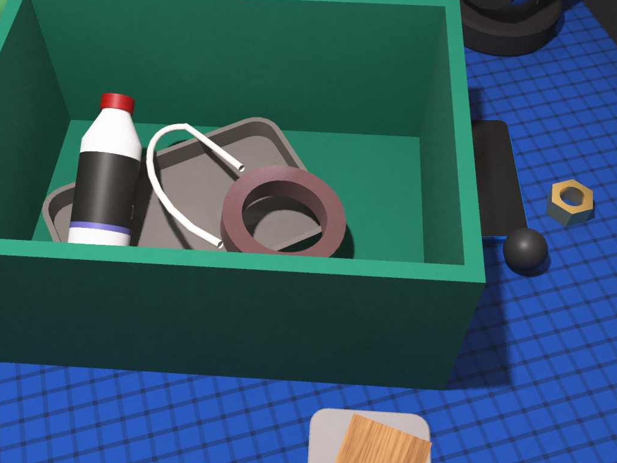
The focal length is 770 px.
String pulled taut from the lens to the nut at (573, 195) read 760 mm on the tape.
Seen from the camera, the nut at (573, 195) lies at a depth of 760 mm.
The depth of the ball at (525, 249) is 688 mm.
